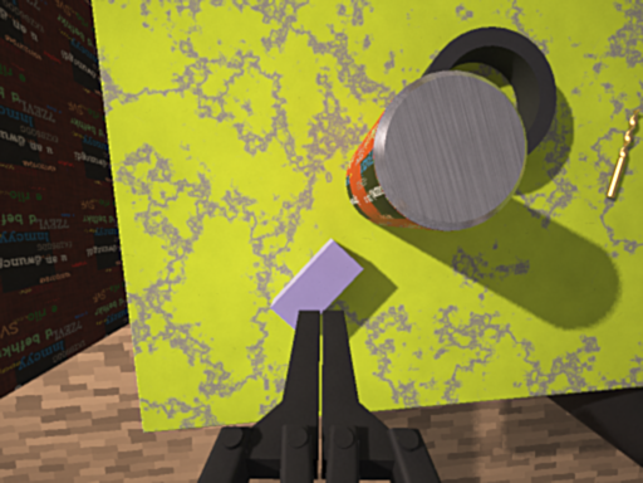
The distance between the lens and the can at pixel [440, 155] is 0.13 metres.
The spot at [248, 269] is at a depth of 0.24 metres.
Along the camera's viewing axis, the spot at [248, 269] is 0.24 metres out.
